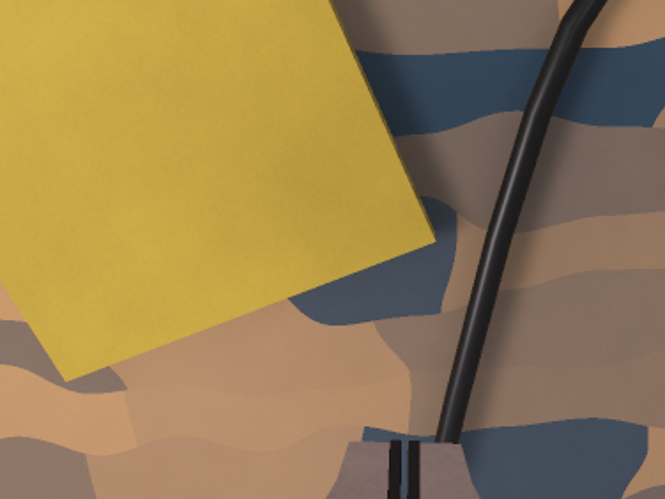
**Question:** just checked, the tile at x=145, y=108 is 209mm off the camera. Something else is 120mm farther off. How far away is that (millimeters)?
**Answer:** 329

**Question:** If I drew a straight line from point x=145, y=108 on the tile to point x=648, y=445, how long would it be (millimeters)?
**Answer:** 143

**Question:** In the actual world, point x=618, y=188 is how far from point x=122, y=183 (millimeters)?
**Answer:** 106

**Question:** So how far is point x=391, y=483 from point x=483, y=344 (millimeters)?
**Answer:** 113

